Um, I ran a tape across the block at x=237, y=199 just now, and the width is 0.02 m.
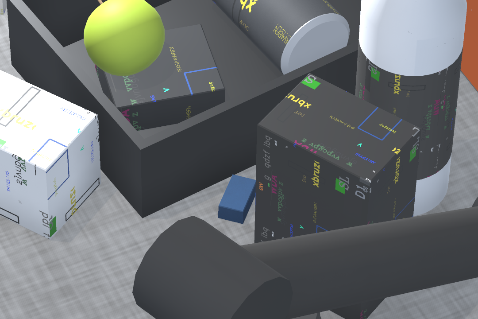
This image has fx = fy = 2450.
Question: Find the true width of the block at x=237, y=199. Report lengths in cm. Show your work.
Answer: Real span: about 2.0 cm (from the question)
So the width is 2.0 cm.
